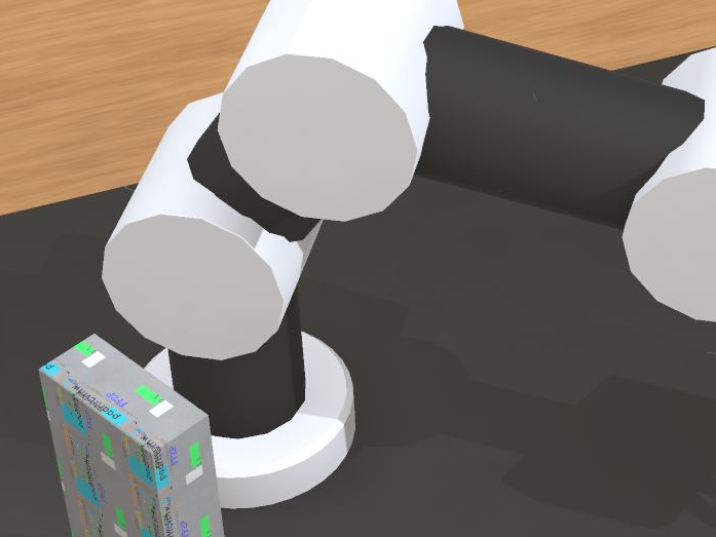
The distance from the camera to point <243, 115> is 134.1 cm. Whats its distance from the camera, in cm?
134.1 cm.

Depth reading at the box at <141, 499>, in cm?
136.7 cm.

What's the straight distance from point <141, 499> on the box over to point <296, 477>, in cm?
22.2 cm.

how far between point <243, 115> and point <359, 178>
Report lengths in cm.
8.5 cm.

